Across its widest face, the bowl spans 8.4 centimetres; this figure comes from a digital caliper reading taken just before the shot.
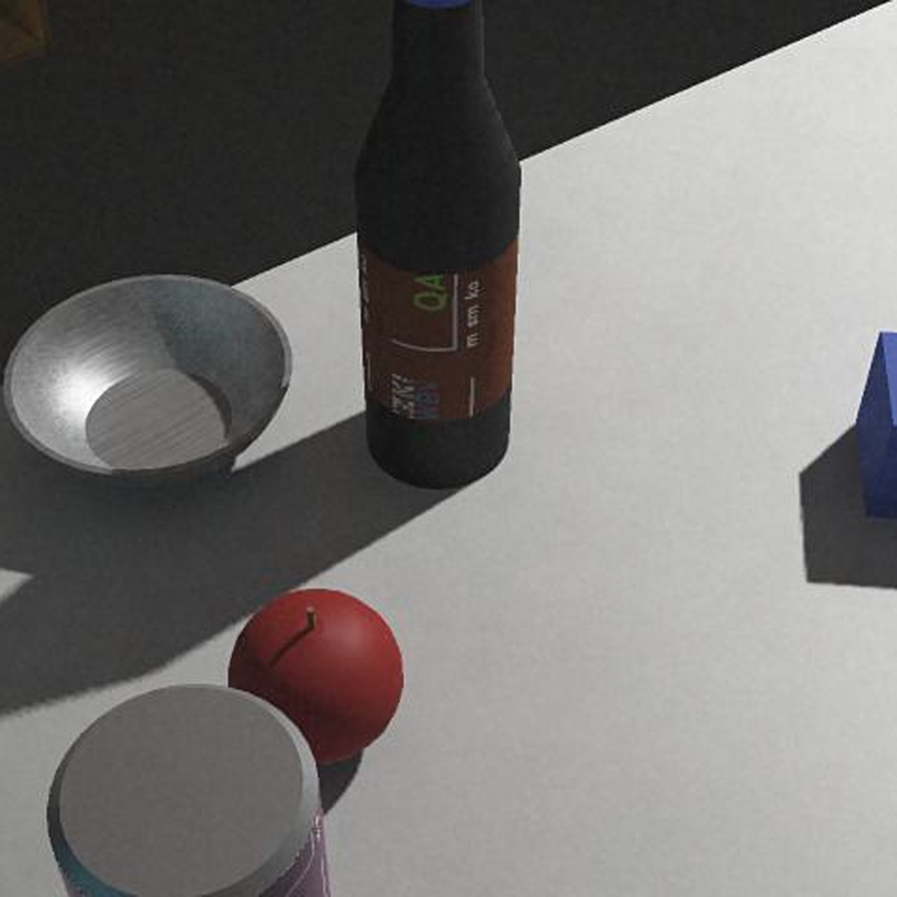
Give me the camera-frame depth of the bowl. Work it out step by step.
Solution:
True size ≈ 8.4 cm (given)
Edges: (4, 381), (288, 381)
Size in pixels = 288 - 4 = 284 px
Focal length ≈ 1630 px
Depth = focal length × true size / size in pixels = 1630 × 8.4 / 284 = 48.2 cm
